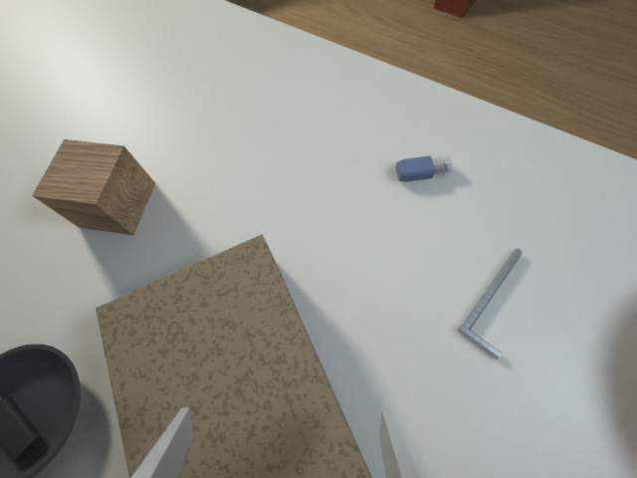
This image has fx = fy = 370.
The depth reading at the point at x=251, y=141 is 13.3 inches.
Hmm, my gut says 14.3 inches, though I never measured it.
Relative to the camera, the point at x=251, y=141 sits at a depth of 13.3 inches.
